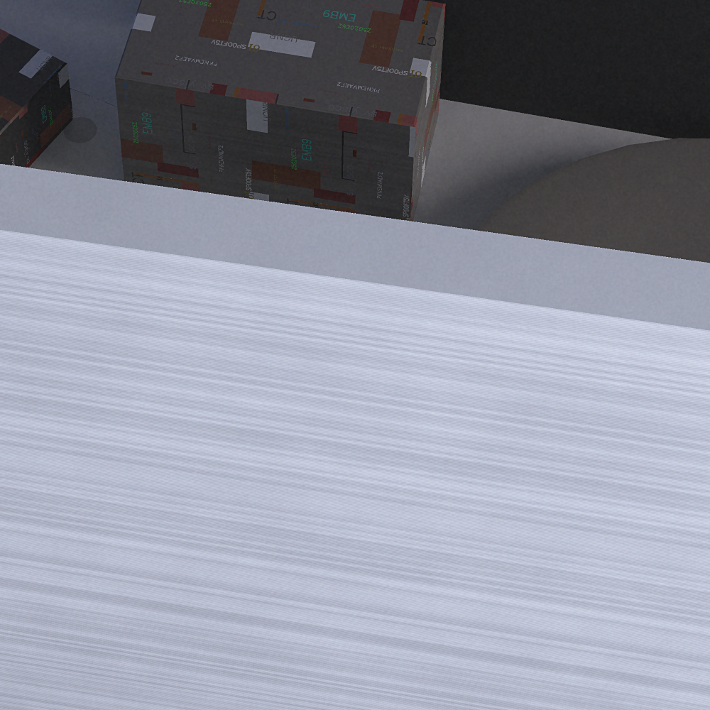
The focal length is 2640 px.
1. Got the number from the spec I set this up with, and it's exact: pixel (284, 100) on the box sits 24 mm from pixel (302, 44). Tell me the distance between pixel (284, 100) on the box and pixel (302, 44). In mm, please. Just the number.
24
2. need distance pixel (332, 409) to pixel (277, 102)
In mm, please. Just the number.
329
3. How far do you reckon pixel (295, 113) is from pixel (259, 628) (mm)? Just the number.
277
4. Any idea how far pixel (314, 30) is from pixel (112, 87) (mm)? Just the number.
93
